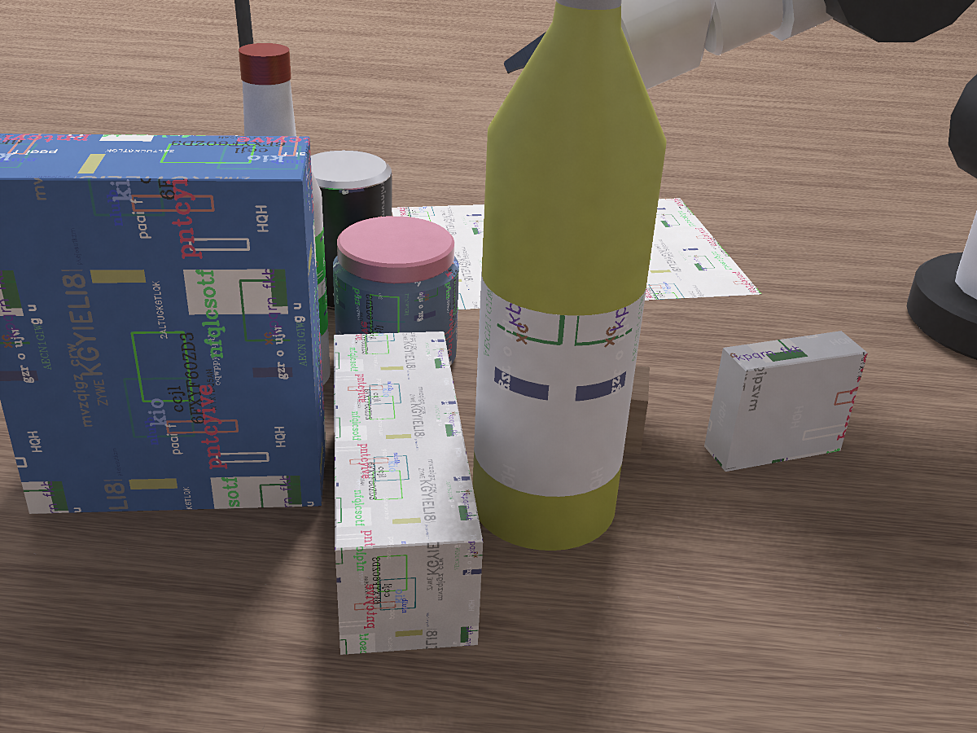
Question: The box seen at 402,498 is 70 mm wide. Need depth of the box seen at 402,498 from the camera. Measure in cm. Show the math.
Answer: True size = 7.0 cm (as stated)
Endpoints: (335, 494), (473, 490)
Apparent size = √((473 − 335)² + (494 − 490)²) = 138 px
Focal length ≈ 1020 px
Depth = focal length × true size / apparent size = 1020 × 7.0 / 138 = 51.7 cm
